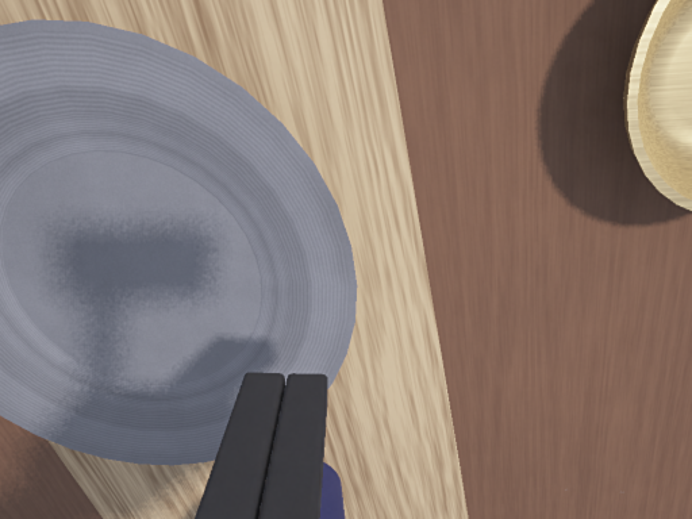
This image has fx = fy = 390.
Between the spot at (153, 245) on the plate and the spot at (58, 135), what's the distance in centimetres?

5.2

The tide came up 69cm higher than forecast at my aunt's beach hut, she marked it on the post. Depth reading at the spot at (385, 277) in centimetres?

17.5

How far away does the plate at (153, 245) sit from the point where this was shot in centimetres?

16.6

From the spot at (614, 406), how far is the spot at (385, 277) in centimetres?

14.2

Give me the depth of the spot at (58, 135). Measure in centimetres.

14.6

